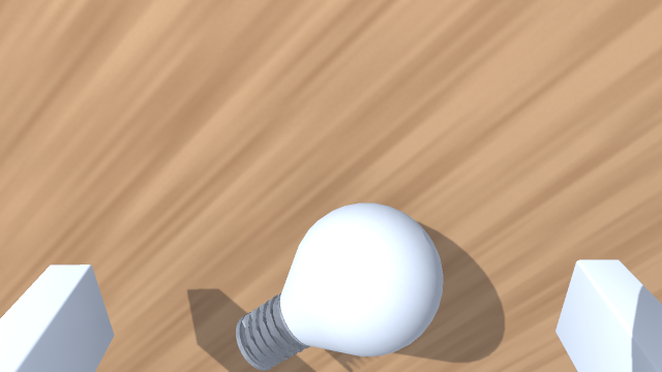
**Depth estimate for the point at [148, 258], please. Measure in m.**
0.12 metres

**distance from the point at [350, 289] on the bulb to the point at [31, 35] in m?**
0.08 metres

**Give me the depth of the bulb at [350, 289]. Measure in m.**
0.09 metres

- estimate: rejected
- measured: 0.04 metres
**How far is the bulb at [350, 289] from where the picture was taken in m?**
0.04 metres

